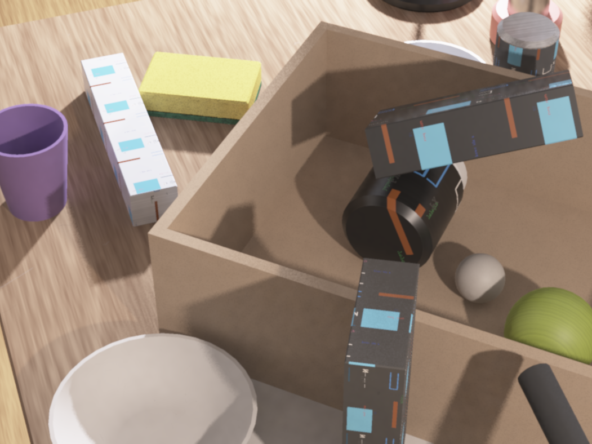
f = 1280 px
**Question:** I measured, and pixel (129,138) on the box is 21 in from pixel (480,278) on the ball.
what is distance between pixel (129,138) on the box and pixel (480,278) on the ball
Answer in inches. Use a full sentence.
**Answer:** A straight line from pixel (129,138) on the box to pixel (480,278) on the ball would be 21 in long.

